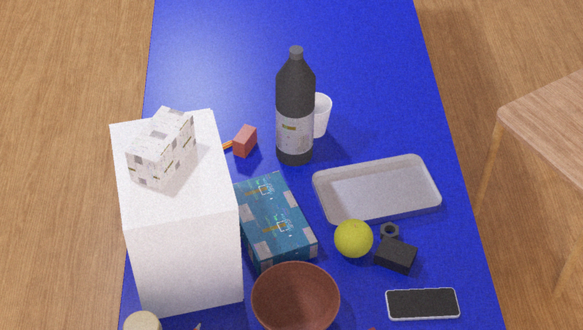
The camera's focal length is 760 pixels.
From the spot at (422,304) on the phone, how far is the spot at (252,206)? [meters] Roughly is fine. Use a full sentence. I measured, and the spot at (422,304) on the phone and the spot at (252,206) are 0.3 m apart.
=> The spot at (422,304) on the phone and the spot at (252,206) are 0.3 m apart.
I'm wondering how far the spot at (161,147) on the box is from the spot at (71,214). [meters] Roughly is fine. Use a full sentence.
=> The segment joining the spot at (161,147) on the box and the spot at (71,214) has a length of 1 m.
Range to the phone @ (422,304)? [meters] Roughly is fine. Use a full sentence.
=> The depth at the phone @ (422,304) is 1.1 m.
